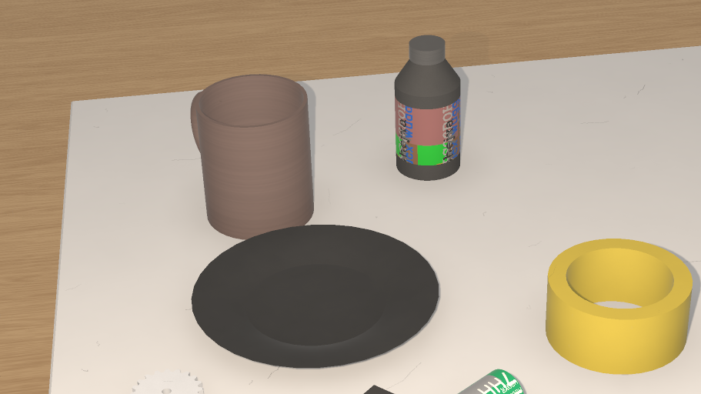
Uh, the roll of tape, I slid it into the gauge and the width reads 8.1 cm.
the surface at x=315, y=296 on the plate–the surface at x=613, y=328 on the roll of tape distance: 19.2 cm
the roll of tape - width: 8.1 cm
